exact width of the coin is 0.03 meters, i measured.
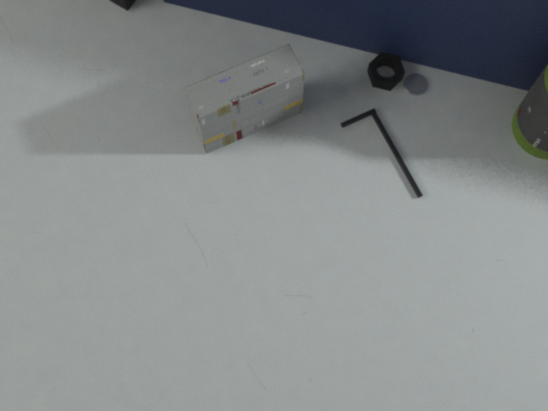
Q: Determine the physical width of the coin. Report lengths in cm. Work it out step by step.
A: Actual size = 3.0 cm (given)
Answer: 3.0 cm
